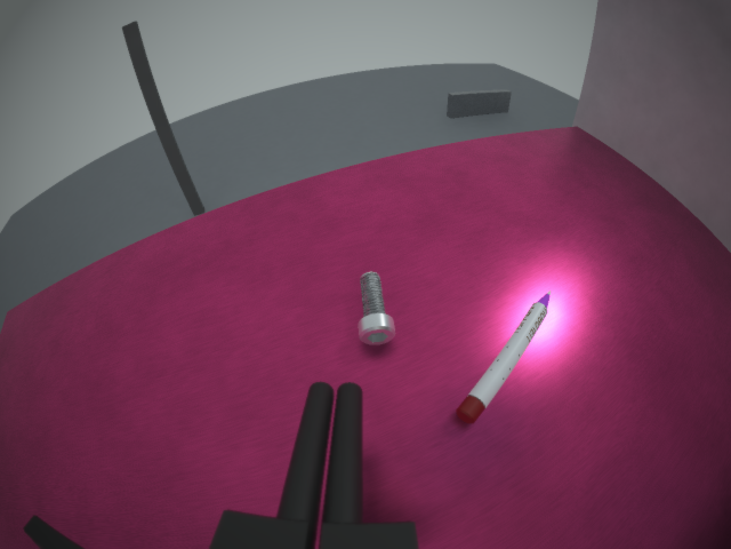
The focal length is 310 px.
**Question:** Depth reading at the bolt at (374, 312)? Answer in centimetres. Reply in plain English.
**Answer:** The depth of the bolt at (374, 312) is 21.4 centimeters.

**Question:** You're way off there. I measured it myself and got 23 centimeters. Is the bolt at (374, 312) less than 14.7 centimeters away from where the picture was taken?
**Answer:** no

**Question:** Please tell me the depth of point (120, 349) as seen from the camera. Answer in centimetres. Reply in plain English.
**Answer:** Measured from the camera, point (120, 349) is 23.7 centimeters away.

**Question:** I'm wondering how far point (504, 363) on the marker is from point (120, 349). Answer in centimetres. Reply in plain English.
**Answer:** The Euclidean distance from point (504, 363) on the marker to point (120, 349) measures 33.9 centimeters.

